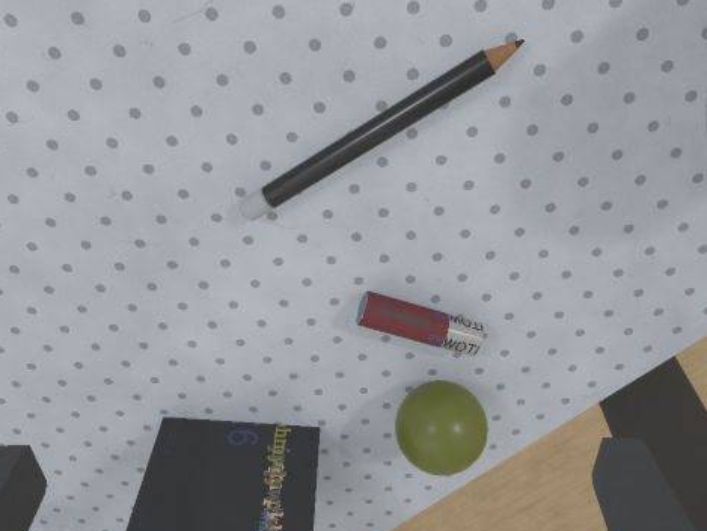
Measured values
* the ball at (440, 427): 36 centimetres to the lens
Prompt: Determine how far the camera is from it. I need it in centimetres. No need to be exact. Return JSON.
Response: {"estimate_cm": 36}

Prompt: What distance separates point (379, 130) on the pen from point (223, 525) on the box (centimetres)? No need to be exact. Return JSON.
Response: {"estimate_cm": 23}

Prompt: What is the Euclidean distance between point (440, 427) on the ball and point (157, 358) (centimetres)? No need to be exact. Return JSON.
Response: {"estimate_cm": 17}

